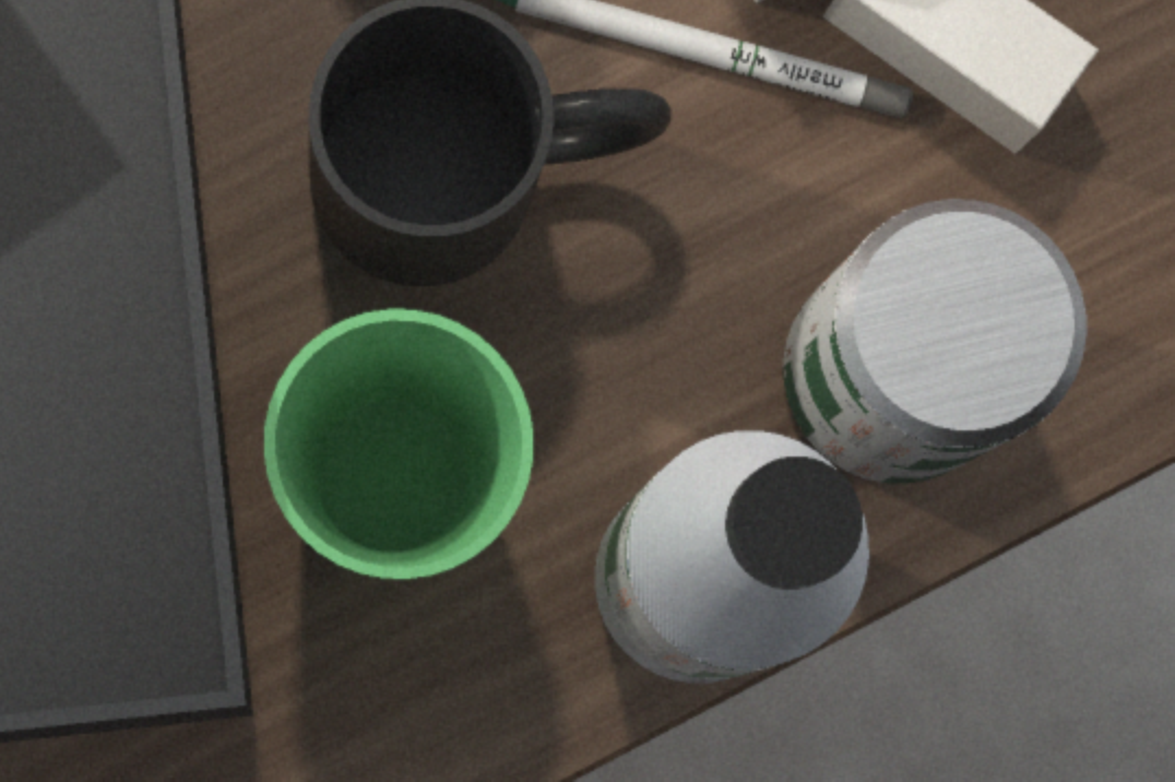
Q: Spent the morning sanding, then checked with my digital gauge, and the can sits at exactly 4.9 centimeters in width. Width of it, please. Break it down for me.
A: True size ≈ 4.9 cm (your figure)
So the width is 4.9 cm.
